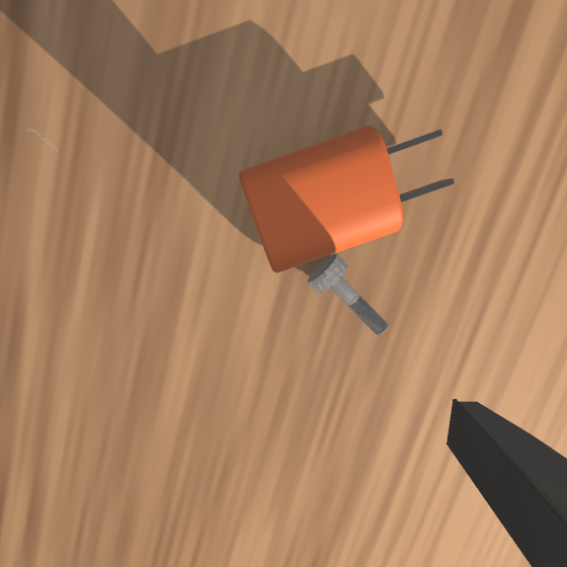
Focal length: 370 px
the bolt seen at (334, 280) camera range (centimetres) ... 10
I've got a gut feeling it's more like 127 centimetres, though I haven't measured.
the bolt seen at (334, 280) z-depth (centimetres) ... 10
